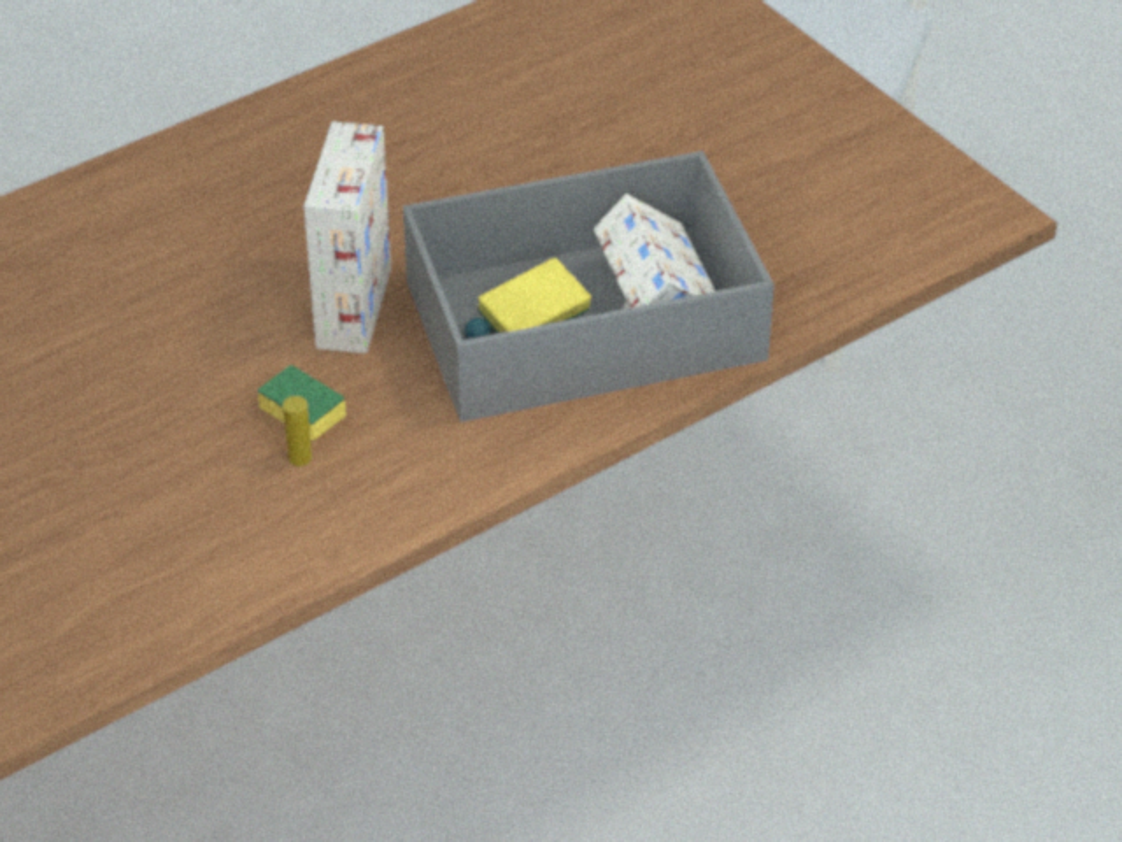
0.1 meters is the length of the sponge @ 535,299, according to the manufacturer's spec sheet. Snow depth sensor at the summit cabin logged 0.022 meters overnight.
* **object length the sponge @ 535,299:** 0.1 meters
